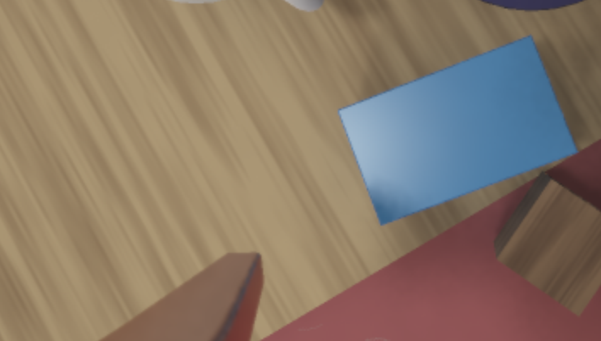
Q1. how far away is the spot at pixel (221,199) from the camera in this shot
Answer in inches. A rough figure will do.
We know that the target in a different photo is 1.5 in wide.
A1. 11 in

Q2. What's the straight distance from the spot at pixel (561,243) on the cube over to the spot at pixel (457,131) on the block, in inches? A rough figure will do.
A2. 2 in

